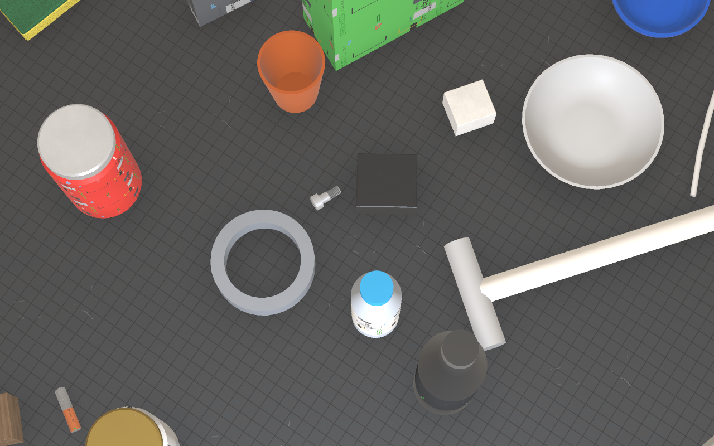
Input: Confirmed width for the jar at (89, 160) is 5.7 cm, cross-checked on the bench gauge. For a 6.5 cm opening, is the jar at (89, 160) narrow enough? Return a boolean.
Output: True
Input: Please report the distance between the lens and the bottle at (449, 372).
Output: 86.3 cm.
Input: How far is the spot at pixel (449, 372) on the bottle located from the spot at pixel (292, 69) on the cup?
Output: 32.1 cm.
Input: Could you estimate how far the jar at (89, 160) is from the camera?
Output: 93.4 cm.
